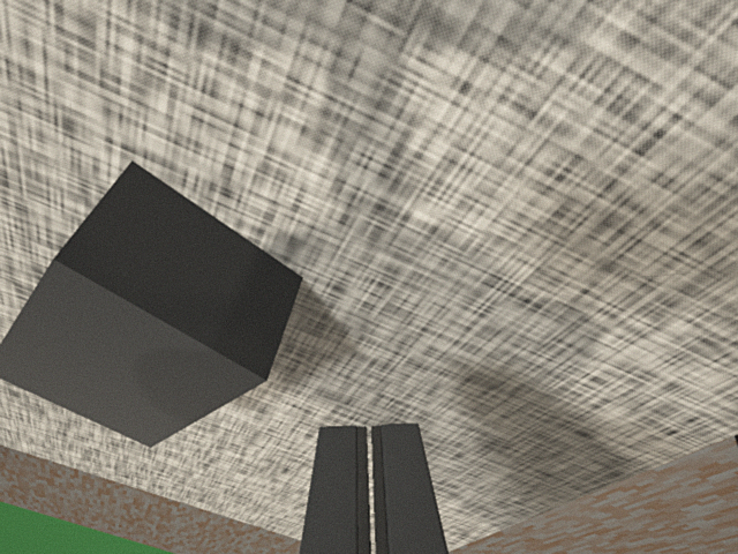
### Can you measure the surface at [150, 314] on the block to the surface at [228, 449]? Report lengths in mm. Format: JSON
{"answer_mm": 140}

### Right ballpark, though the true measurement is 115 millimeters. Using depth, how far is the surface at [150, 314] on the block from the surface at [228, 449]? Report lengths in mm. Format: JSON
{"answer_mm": 115}

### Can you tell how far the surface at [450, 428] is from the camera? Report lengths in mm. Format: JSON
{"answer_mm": 150}

